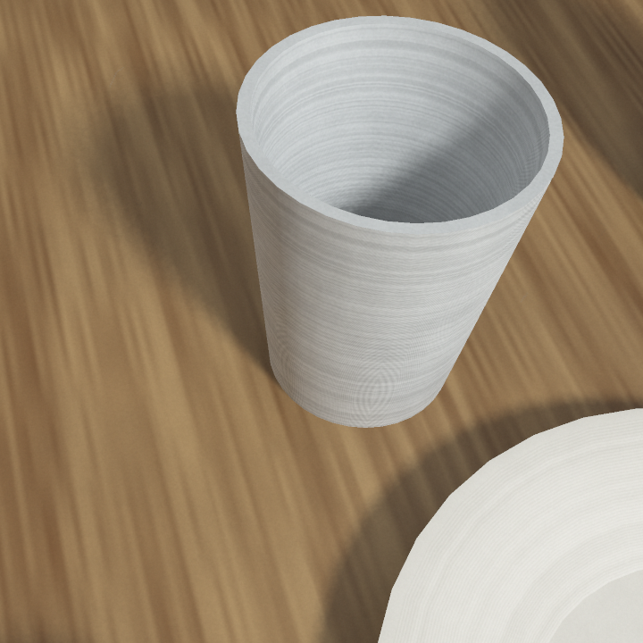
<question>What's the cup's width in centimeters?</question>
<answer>Approx. 6.6cm.</answer>
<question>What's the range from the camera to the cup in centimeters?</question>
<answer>Approx. 28.9cm.</answer>
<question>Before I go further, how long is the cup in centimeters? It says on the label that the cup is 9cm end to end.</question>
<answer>9cm.</answer>
